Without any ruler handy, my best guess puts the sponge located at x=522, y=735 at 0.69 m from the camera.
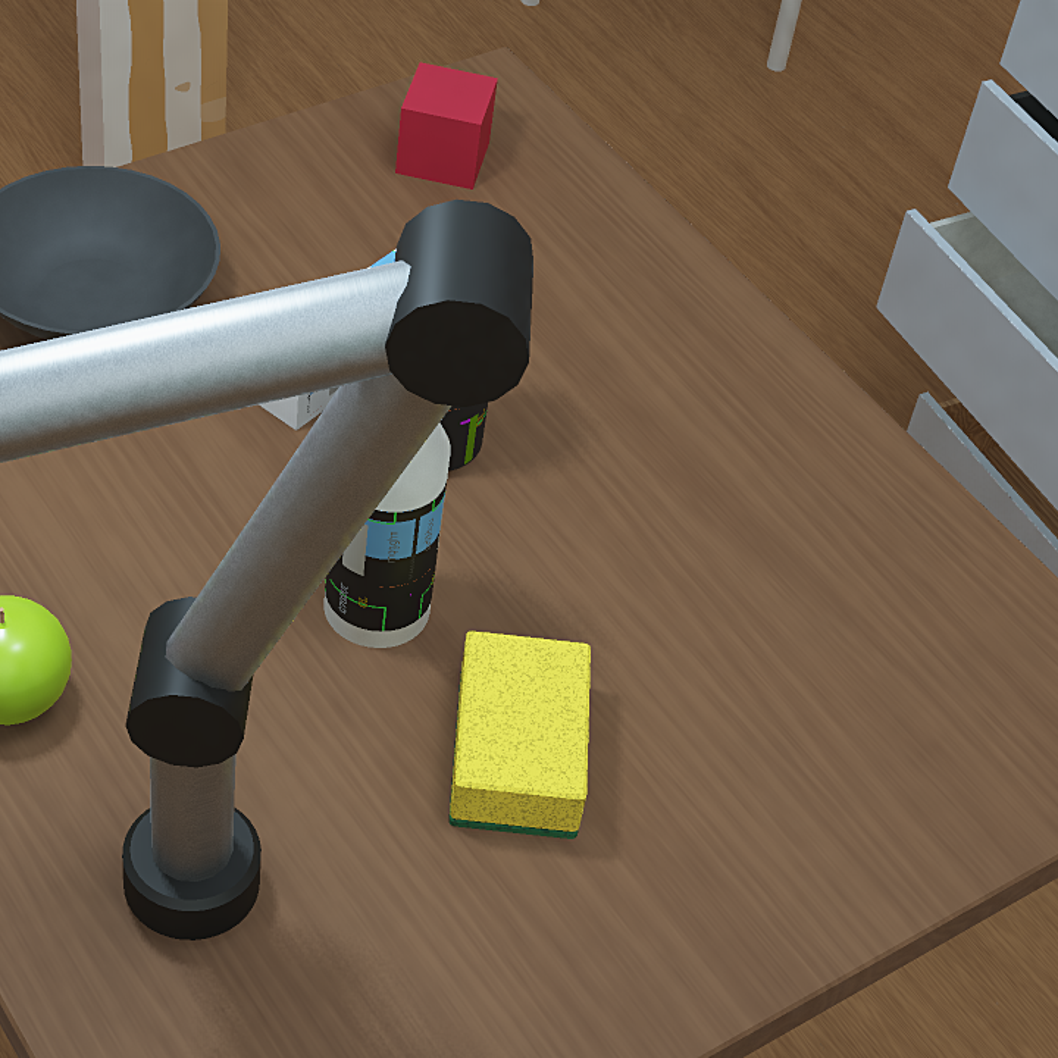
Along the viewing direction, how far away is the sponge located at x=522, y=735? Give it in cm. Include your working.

True span ~ 11.2 cm
Opposite edges: (515, 833), (530, 638)
Span in pixels = sqrt((530 - 515)**2 + (833 - 638)**2) = 196 px
Focal length ~ 2190 px
Distance from the camera = focal length * true span / span in pixels = 2190 * 11.2 / 196 = 125.1 cm
